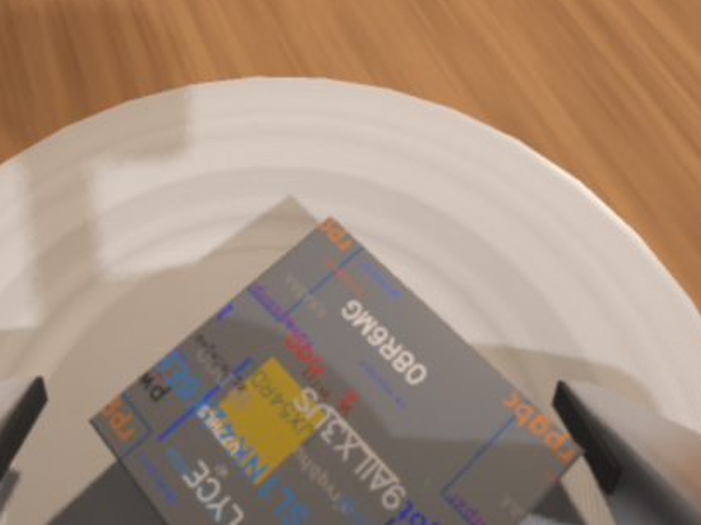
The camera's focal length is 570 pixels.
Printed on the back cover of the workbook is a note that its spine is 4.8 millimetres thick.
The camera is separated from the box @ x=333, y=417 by 107 millimetres.
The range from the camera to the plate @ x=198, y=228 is 154 millimetres.
